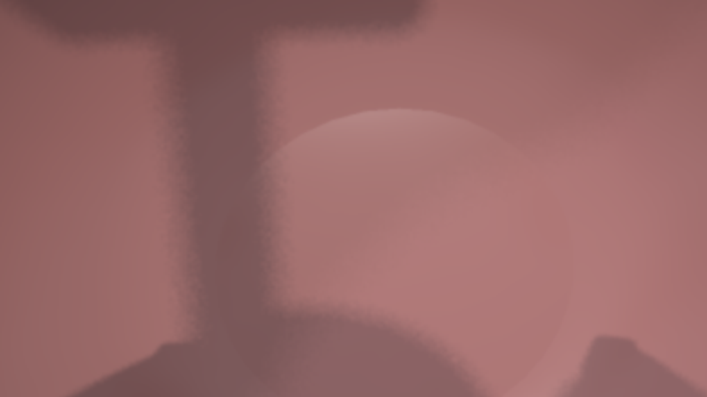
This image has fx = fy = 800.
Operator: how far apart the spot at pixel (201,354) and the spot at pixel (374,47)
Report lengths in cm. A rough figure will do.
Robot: 8 cm
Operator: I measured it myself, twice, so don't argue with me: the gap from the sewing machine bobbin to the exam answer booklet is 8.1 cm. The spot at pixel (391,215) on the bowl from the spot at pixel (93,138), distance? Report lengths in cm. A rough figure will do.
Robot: 6 cm
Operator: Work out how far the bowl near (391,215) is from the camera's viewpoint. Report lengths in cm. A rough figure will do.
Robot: 16 cm
